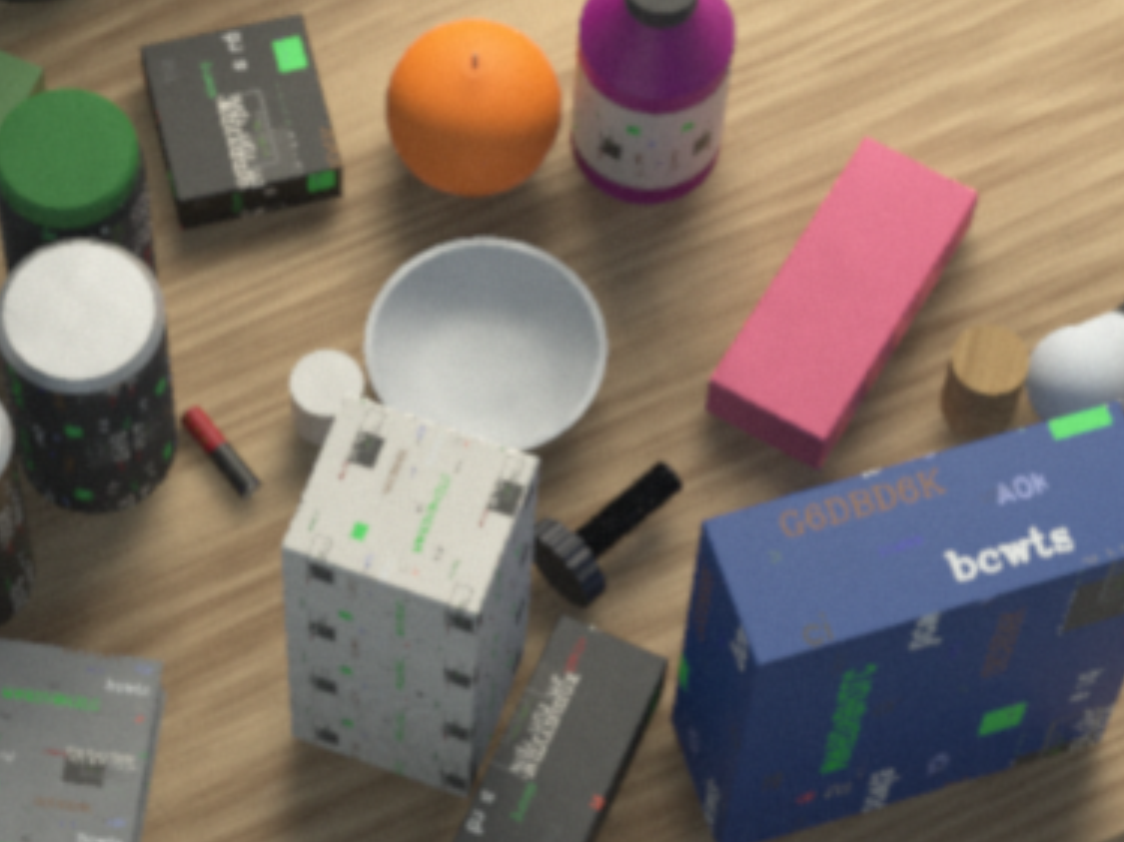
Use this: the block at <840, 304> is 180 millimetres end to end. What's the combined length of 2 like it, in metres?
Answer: Going by the figure you gave, it's 0.36m.
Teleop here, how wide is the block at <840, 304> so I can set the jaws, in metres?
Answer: 0.07m wide.
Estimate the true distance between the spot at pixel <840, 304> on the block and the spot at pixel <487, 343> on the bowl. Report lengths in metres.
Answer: I get 0.19m.
